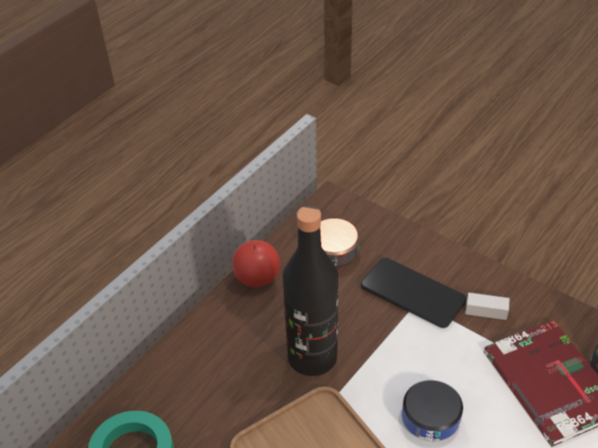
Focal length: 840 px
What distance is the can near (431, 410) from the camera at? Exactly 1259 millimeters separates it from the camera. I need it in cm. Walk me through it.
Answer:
Depth = 125.9 cm (given)
Answer: 125.9 cm
